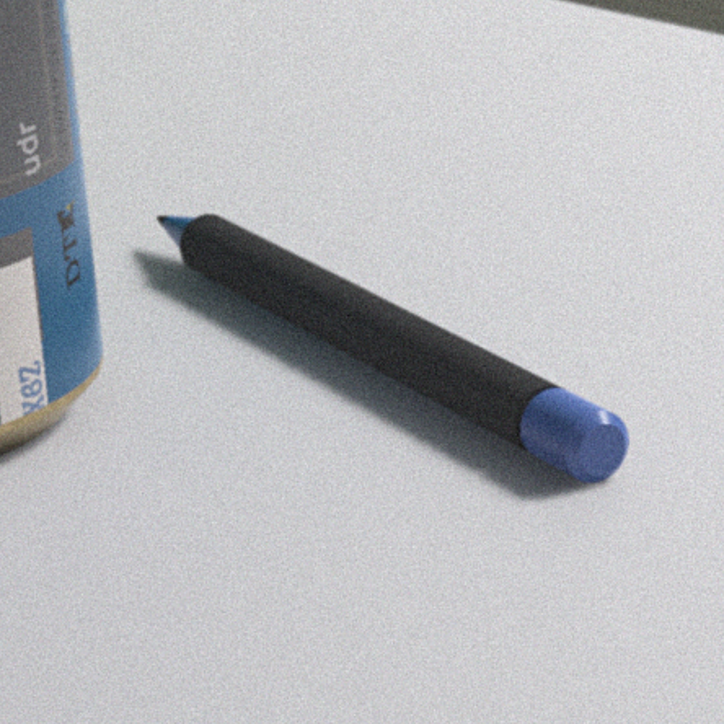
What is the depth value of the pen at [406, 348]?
32.7 centimeters.

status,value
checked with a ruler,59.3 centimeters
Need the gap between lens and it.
59.3 centimeters.

